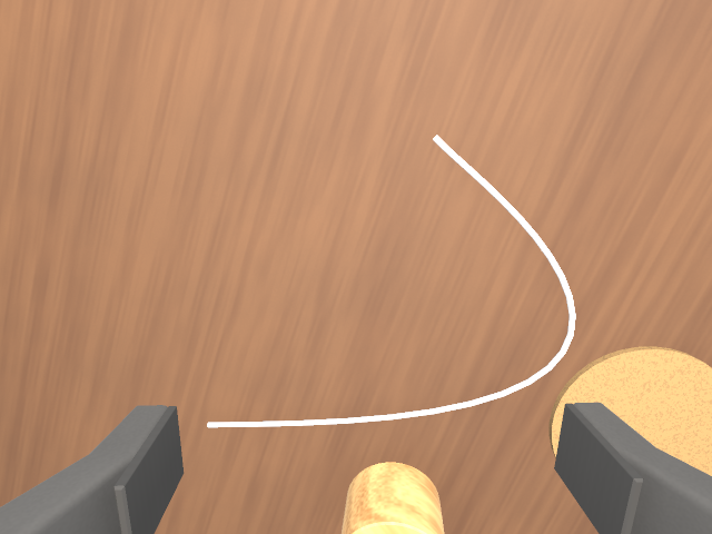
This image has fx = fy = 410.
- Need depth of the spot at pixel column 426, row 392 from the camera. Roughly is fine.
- 9 in
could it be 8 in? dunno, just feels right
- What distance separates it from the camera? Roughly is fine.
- 9 in
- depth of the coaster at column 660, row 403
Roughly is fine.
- 9 in
